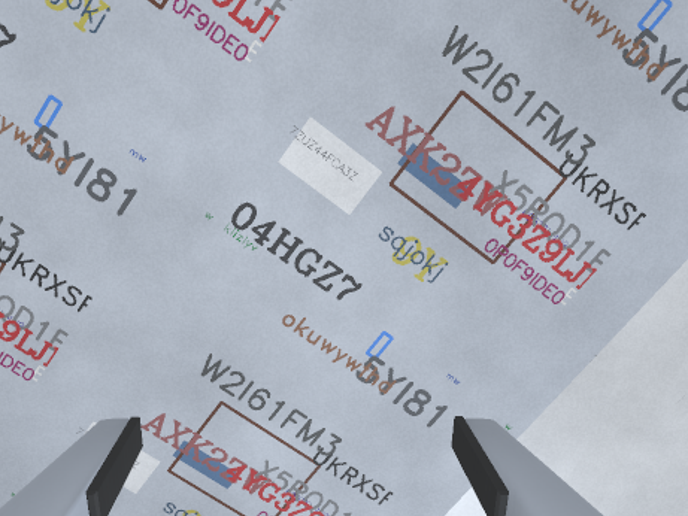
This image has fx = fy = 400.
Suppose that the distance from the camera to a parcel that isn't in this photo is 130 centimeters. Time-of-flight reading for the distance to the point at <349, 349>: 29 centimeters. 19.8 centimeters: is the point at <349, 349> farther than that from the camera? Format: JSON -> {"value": true}
